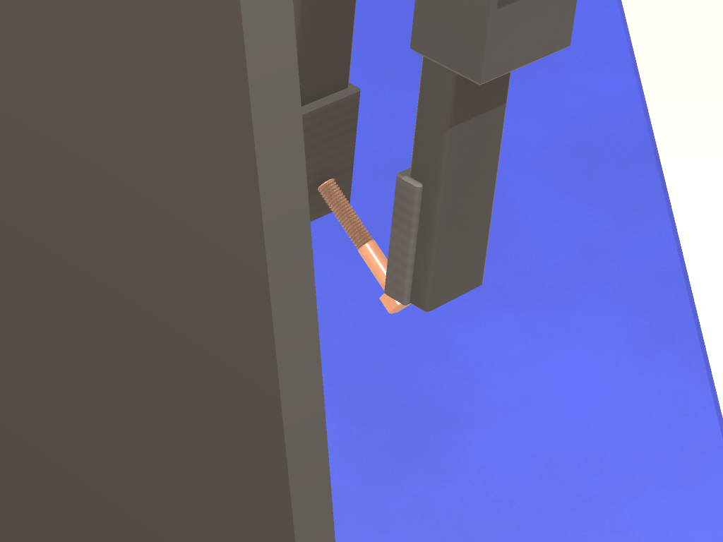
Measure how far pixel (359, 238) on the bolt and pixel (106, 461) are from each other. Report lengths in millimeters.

~163 mm

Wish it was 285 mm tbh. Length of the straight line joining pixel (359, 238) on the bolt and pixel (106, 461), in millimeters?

~163 mm

